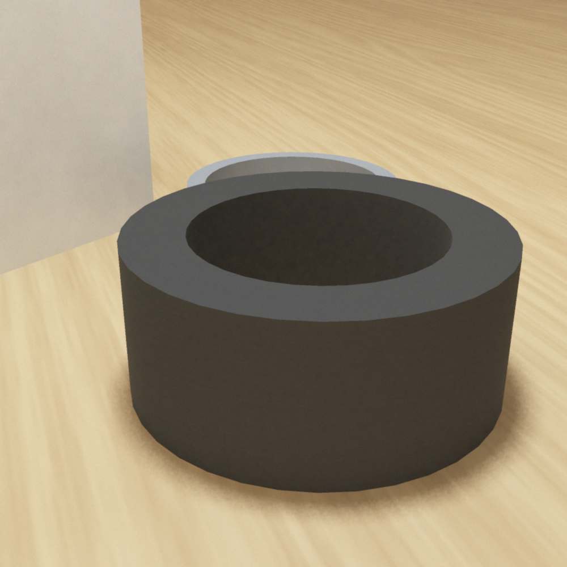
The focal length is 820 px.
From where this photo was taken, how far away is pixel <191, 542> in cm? 18.8 centimetres
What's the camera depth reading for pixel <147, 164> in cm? 36.8 centimetres
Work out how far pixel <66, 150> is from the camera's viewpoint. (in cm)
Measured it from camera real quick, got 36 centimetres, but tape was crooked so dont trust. 33.2 centimetres
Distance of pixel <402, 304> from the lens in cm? 19.2 centimetres
